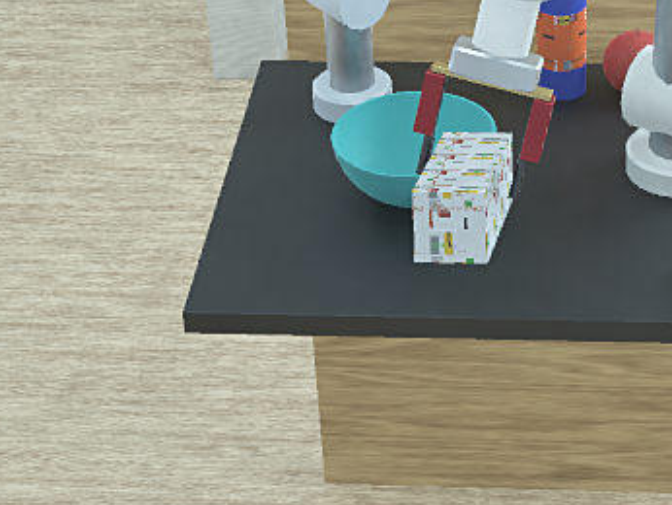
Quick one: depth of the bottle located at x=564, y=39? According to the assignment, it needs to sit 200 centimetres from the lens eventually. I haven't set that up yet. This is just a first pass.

approximately 259 centimetres

